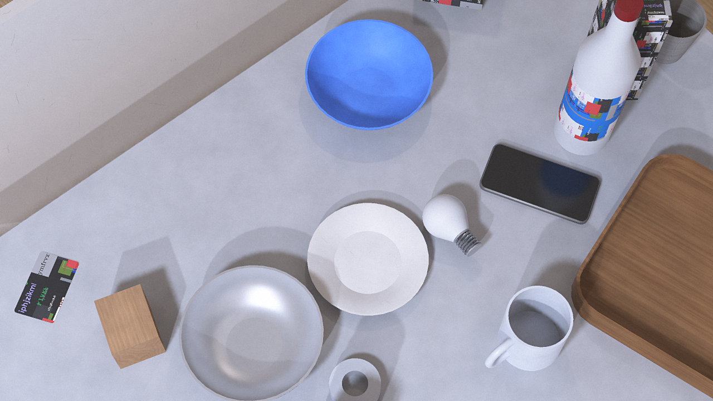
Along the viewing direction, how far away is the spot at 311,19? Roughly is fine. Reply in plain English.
Approximately 1.9 metres.
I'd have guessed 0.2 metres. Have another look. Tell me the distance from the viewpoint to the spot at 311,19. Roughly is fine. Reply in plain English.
It's 1.9 metres away.
